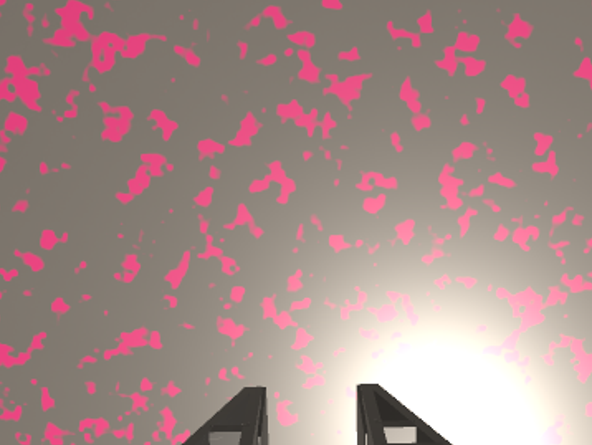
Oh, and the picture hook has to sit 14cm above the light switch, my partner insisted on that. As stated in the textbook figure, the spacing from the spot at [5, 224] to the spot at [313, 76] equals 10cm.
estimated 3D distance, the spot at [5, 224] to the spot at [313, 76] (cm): 10
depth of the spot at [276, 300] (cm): 22.4
